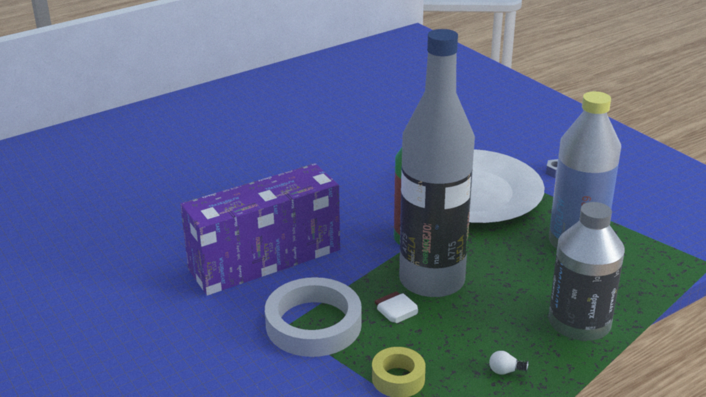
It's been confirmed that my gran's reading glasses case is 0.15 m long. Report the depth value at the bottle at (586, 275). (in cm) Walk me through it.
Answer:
True span ~ 15.1 cm
Opposite edges: (575, 339), (598, 202)
Span in pixels = sqrt((598 - 575)**2 + (339 - 202)**2) = 139 px
Focal length ~ 930 px
Depth = focal length * true span / span in pixels = 930 * 15.1 / 139 = 101.0 cm
